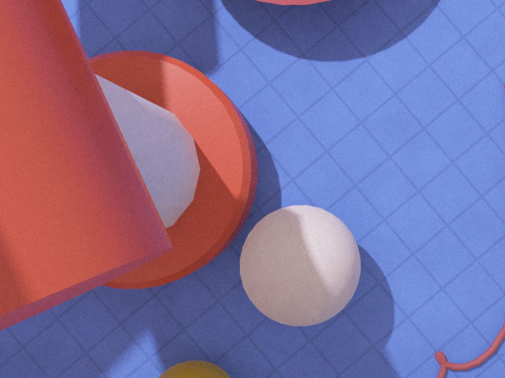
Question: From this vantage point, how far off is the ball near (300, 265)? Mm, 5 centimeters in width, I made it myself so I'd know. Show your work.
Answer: Real size = 5.0 cm (your figure)
Edges: (240, 265), (360, 265)
Size in pixels = 360 − 240 = 120 px
Focal length ≈ 570 px
Distance = focal length × real size / size in pixels = 570 × 5.0 / 120 = 23.8 cm
